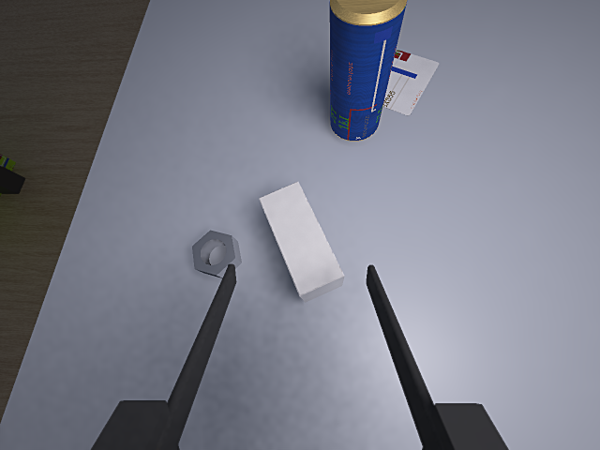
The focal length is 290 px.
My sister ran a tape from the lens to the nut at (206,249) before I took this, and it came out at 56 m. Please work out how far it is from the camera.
56 m can't be right. It looks like about 0.276 m.
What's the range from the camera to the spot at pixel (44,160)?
Looks like 1.401 m.
